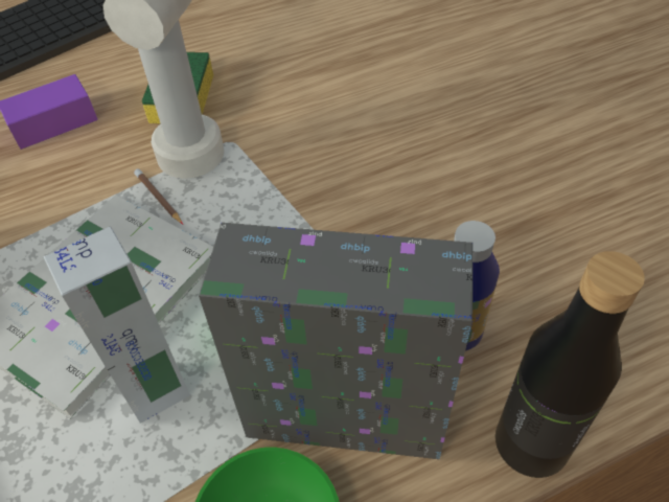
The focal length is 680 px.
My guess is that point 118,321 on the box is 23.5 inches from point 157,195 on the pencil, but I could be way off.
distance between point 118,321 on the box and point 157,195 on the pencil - 11 inches.
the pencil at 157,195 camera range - 28.5 inches.
